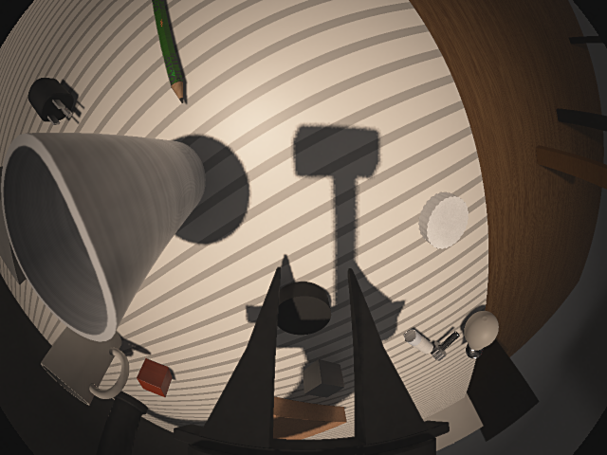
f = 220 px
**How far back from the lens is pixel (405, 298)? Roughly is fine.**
17 cm

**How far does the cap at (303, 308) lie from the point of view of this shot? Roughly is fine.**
14 cm

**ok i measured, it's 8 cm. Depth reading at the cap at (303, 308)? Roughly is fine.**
8 cm

